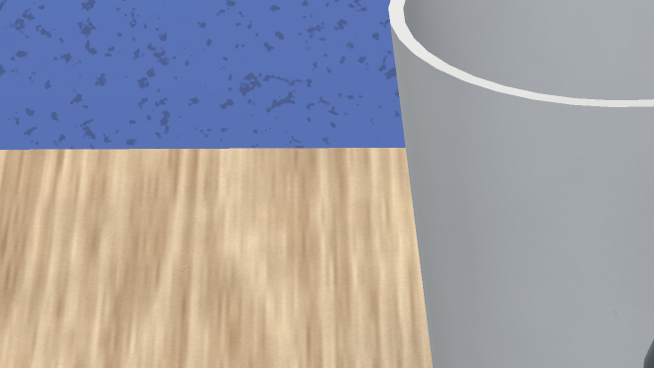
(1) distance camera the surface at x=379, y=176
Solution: About 35.6 inches
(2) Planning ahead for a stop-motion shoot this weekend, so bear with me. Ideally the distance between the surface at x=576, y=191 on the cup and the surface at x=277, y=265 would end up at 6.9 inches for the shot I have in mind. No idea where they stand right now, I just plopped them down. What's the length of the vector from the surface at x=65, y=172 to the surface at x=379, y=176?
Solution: About 3.1 inches
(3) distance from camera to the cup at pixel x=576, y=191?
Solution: About 27.3 inches
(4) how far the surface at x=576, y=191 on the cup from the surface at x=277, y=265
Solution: About 7.1 inches
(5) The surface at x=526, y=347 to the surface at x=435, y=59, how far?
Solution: About 2.5 inches
